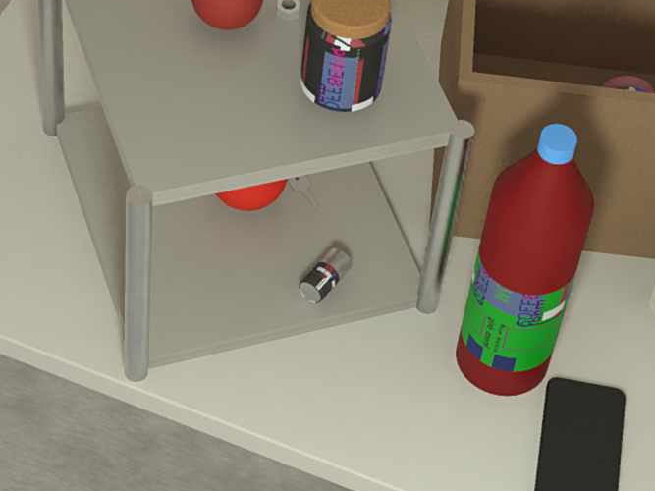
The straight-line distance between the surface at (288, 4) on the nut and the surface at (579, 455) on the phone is 0.48m.
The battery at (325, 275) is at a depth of 1.87m.
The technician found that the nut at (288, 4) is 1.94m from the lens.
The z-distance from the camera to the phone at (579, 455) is 1.97m.
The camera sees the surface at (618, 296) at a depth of 2.11m.
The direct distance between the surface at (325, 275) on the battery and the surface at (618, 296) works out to 0.32m.
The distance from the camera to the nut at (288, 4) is 1.94m.
